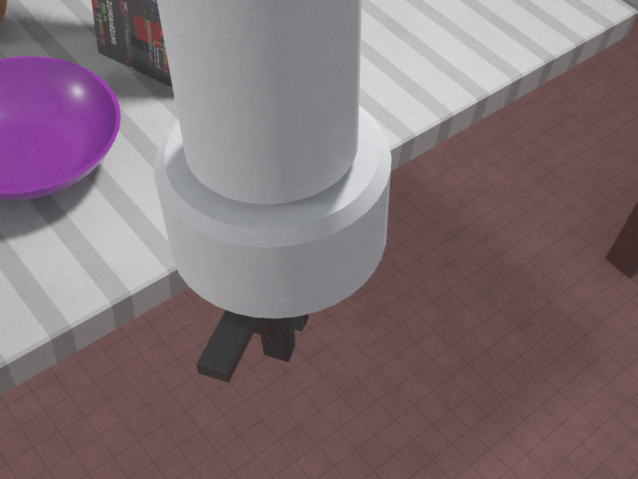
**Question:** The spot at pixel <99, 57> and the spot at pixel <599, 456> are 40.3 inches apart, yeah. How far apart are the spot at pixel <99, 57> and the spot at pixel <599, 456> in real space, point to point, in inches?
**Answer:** 40.3 inches, as you mentioned.

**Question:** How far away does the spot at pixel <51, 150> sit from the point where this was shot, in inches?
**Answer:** The depth is 21.8 inches.

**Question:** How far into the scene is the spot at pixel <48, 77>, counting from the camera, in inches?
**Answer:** 22.5 inches.

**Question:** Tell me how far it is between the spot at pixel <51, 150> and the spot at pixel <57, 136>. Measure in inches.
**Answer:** Straight line: 0.5 inches.

